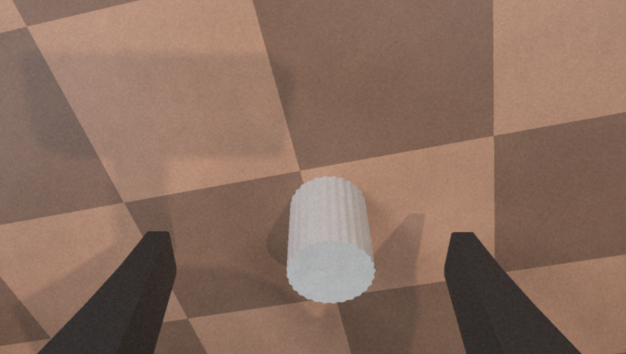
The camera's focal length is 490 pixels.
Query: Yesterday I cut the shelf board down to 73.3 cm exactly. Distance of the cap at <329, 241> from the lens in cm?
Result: ~11.8 cm
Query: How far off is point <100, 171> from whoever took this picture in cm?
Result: ~13.9 cm
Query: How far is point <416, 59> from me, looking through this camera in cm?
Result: ~12 cm
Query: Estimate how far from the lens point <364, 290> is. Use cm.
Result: ~12.7 cm
